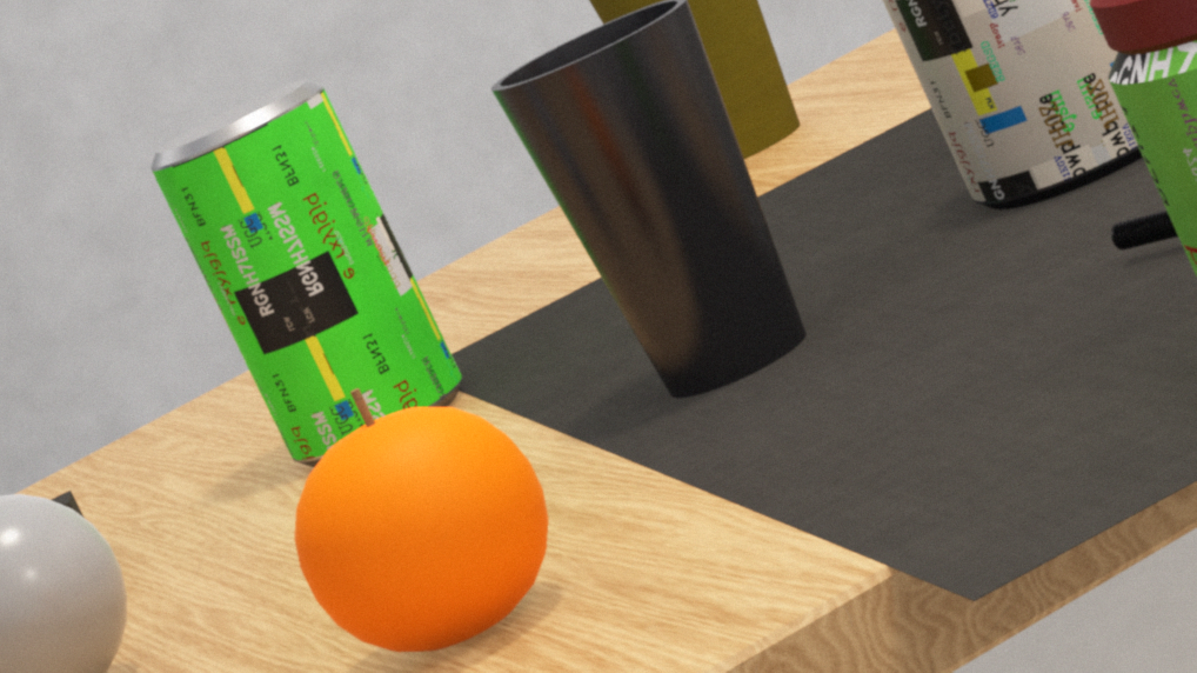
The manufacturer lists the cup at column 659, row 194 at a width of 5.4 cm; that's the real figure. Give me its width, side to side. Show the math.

True span ~ 5.4 cm (from the question)
There's nothing to calculate: the width is 5.4 cm.
